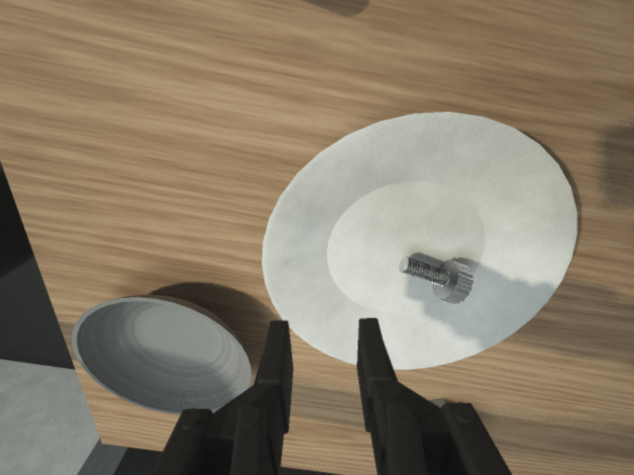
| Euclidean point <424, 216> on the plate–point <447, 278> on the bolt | 3.8 cm |
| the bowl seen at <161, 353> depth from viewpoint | 23.3 cm |
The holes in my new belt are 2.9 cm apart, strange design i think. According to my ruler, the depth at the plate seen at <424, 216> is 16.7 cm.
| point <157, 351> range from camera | 23.3 cm |
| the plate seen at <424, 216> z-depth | 16.7 cm |
